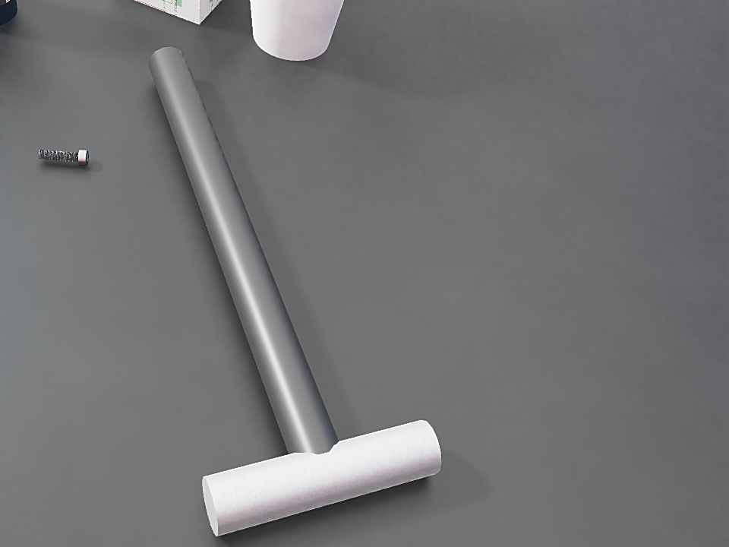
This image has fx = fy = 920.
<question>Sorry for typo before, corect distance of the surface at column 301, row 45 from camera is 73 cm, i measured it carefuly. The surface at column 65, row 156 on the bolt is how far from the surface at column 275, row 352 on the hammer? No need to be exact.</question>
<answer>22 cm</answer>
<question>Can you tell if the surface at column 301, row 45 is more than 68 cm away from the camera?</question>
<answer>yes</answer>
